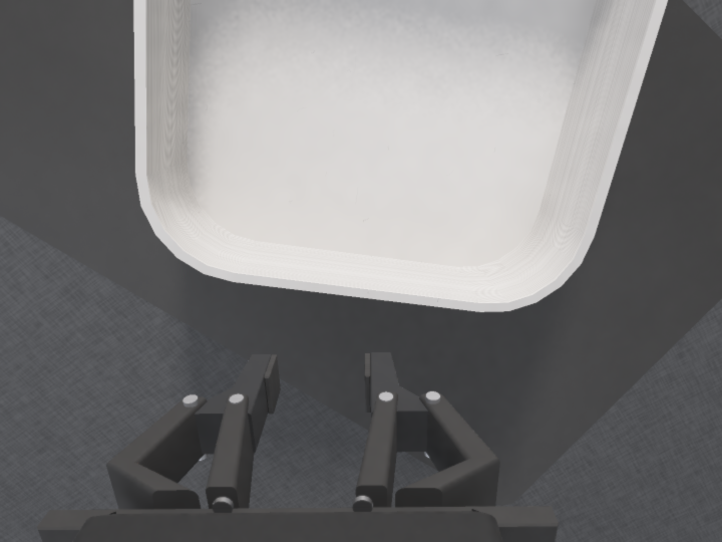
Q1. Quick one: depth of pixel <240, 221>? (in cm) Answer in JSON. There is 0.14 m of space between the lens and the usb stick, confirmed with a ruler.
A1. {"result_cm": 32.8}

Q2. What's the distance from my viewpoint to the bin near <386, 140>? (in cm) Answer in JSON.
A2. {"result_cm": 31.3}

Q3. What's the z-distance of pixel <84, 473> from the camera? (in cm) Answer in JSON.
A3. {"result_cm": 39.7}

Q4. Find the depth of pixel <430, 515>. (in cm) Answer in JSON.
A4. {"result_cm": 10.8}

